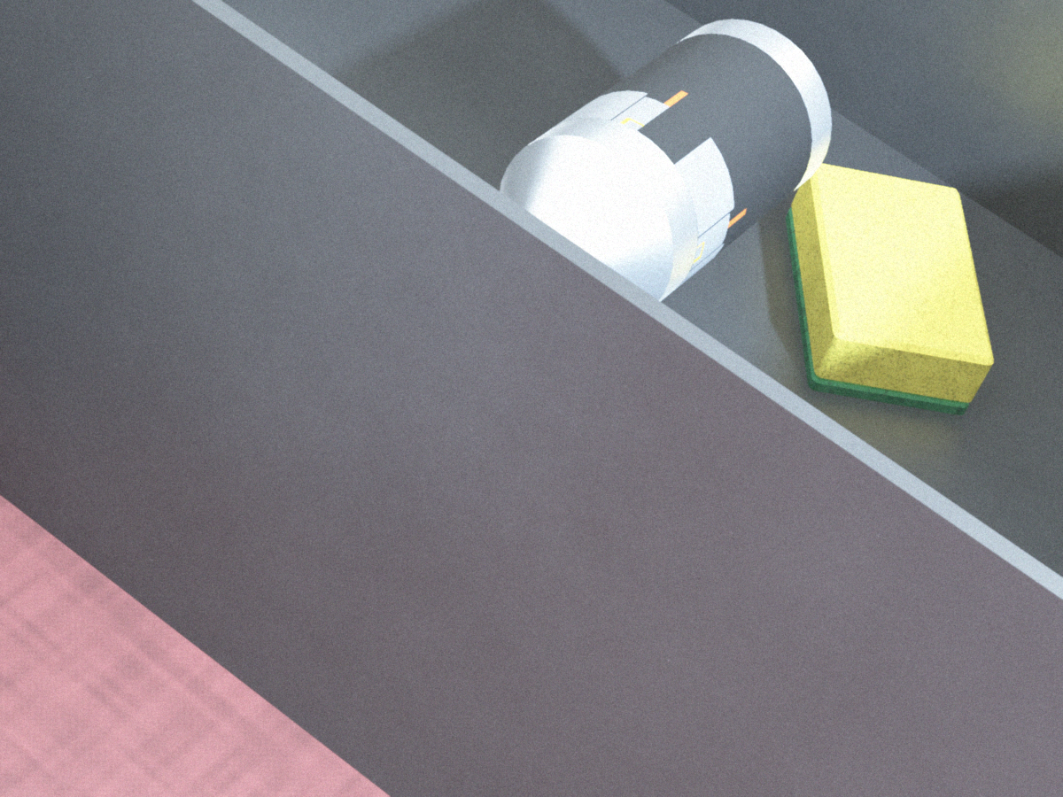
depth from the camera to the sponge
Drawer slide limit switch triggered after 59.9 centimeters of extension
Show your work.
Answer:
Physical size ~ 6.6 cm
Edges: (796, 302), (976, 278)
Apparent size = sqrt((976 - 796)**2 + (302 - 278)**2) = 182 px
Focal length ~ 2460 px
Depth = focal length * physical size / apparent size = 2460 * 6.6 / 182 = 89.2 cm
